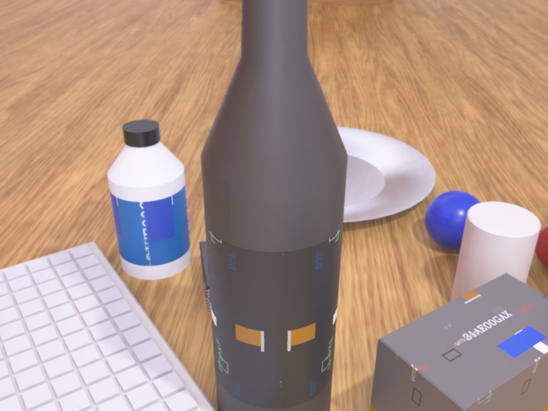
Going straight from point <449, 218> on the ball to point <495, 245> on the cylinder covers 10.3 cm.
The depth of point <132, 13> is 159 cm.
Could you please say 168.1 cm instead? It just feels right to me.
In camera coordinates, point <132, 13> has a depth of 159 cm.
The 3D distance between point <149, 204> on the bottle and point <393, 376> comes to 24.6 cm.
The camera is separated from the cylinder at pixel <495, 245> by 42.1 cm.
